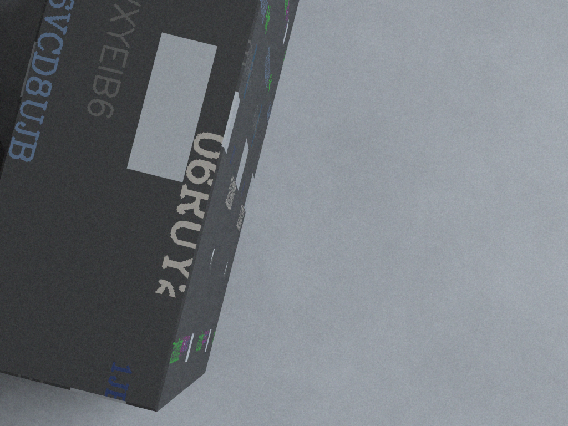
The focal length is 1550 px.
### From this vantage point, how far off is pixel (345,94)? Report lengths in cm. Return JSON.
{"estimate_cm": 74.7}

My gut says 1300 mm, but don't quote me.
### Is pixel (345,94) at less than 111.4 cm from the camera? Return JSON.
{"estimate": true}

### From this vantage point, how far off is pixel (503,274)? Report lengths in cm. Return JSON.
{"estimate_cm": 74.1}

